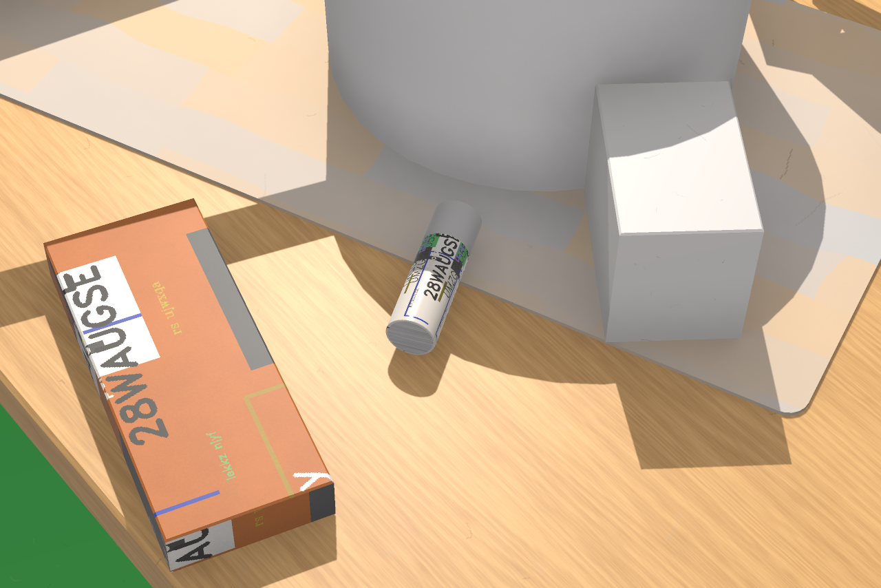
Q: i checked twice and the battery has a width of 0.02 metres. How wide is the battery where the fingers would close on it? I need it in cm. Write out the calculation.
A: Physical size ≈ 2.0 cm (your figure)
There's nothing to calculate: the width is 2.0 cm.
